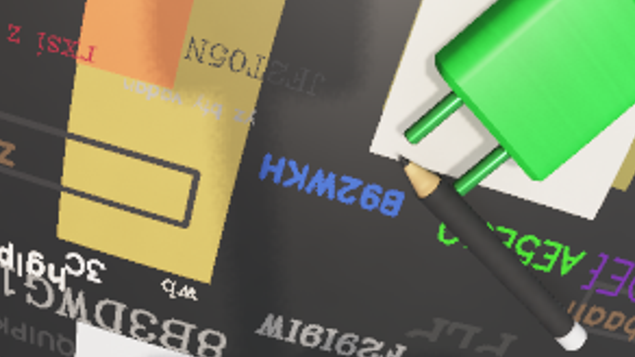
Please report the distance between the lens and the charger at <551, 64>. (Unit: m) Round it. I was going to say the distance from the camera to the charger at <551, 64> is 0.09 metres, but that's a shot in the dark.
about 0.13 metres

